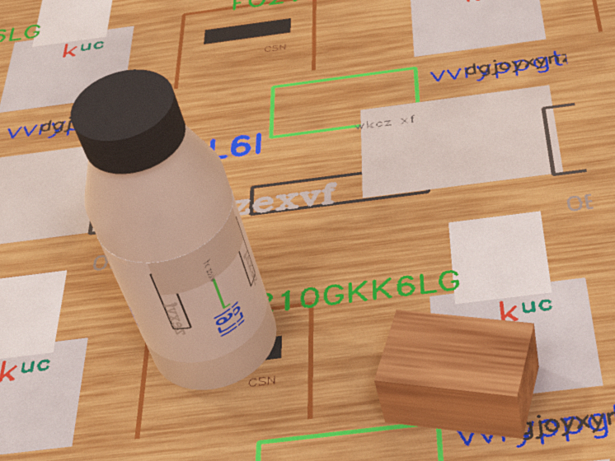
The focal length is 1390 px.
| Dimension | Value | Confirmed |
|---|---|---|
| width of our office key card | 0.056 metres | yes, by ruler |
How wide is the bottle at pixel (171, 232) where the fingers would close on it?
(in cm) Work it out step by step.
Depth: about 41.8 cm
Edge pixels: (106, 255), (235, 203)
Size in pixels = sqrt((235 - 106)^2 + (255 - 203)^2) = 139 px
Real size = depth * size in pixels / focal length = 41.8 * 139 / 1390 = 4.2 cm
